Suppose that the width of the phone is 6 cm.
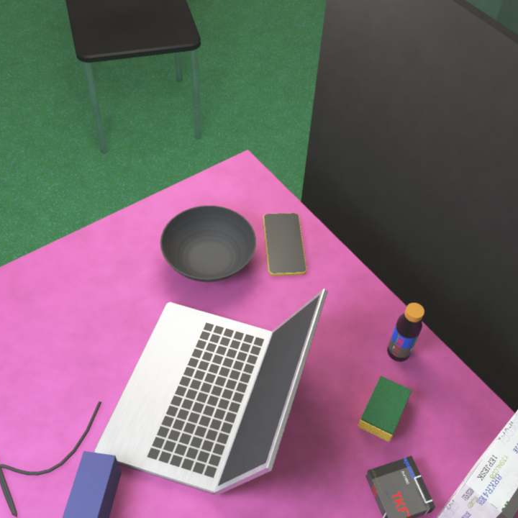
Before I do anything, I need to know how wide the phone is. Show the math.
Real size = 6.0 cm, as given
Answer: 6.0 cm
